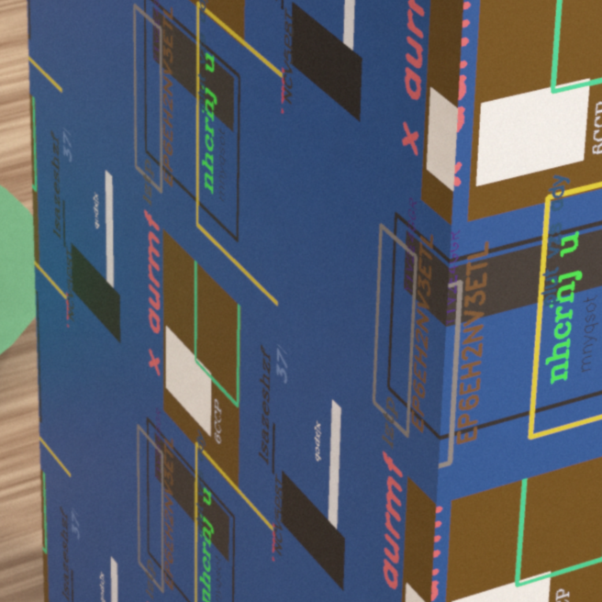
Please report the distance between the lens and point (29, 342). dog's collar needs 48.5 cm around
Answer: 89.5 cm
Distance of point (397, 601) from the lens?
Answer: 57.7 cm
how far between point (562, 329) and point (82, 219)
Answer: 17.4 cm
